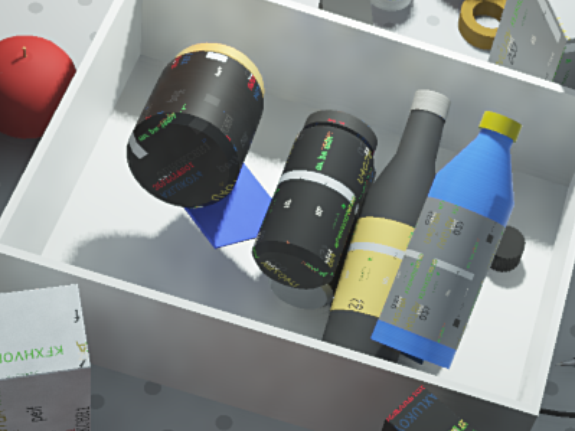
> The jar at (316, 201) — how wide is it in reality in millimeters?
62 mm
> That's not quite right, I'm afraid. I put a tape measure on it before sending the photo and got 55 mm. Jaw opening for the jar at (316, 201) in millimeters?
55 mm
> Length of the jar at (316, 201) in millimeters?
122 mm
